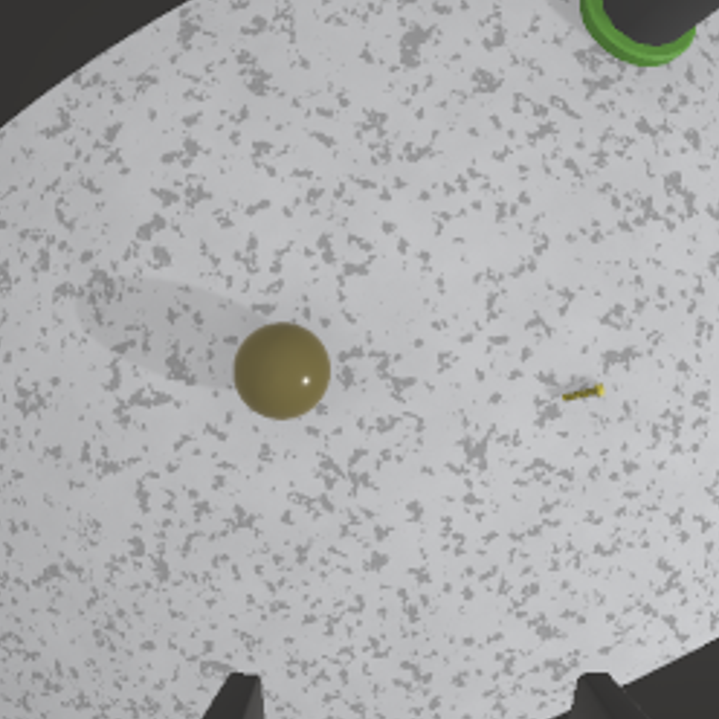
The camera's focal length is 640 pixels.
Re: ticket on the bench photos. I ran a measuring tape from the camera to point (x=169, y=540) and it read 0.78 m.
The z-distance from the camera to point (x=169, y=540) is 0.78 m.
